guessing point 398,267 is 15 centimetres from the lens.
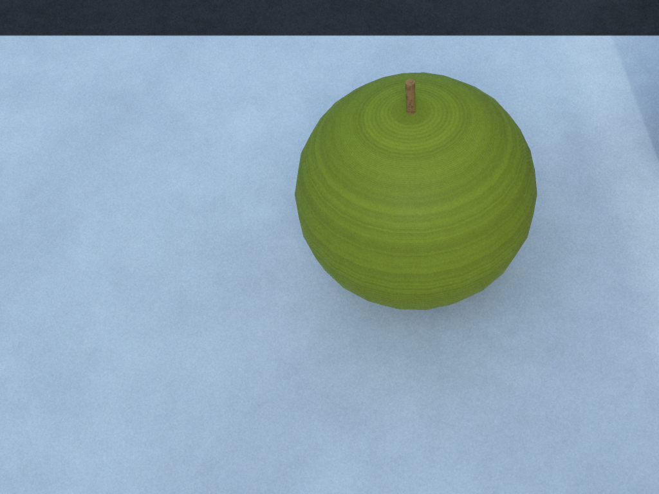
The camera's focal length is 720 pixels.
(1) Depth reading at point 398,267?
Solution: 19.5 centimetres
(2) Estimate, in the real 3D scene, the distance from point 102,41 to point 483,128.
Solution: 22 centimetres
